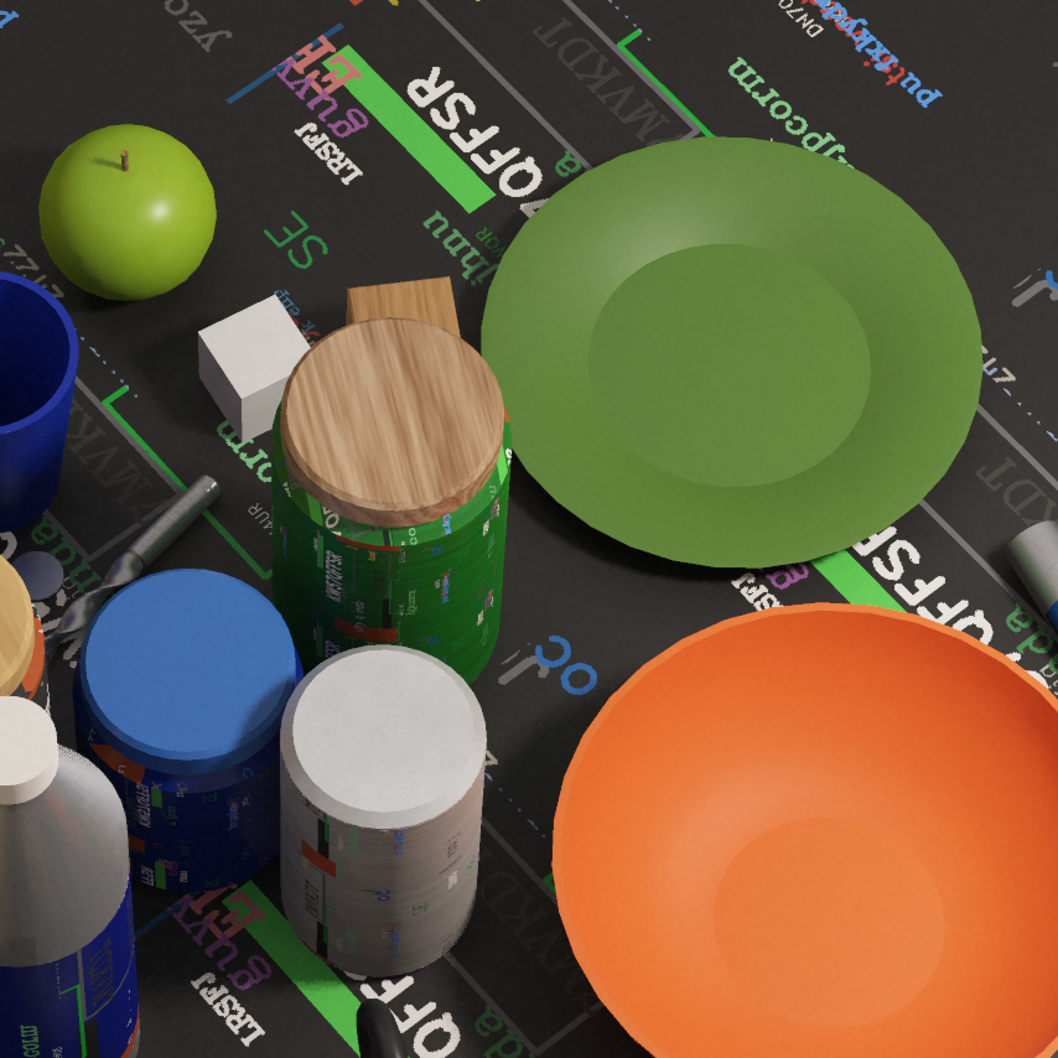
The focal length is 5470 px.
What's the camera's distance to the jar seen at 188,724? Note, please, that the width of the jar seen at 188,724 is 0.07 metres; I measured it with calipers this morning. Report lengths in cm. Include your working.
Real size = 7.0 cm (your figure)
Endpoints: (74, 715), (279, 742)
Size in pixels = √((279 - 74)² + (742 - 715)²) = 207 px
Depth = focal length × real size / size in pixels = 5470 × 7.0 / 207 = 185.0 cm
